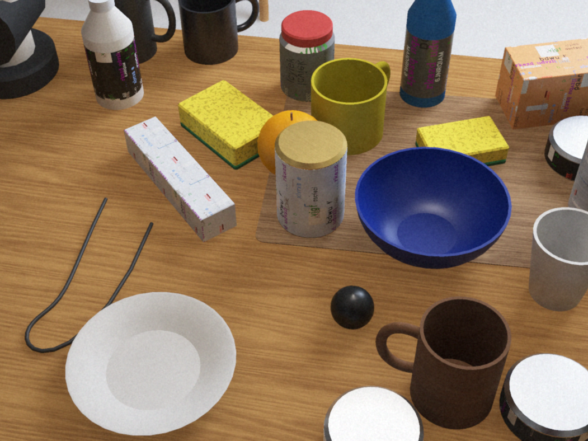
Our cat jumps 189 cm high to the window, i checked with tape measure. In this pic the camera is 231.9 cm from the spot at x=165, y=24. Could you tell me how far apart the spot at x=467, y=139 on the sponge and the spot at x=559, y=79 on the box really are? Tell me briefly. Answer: I get 11.6 cm.
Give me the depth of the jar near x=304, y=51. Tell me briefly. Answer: The camera is 94 cm from the jar near x=304, y=51.
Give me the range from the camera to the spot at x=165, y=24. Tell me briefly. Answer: It's 231.9 cm.
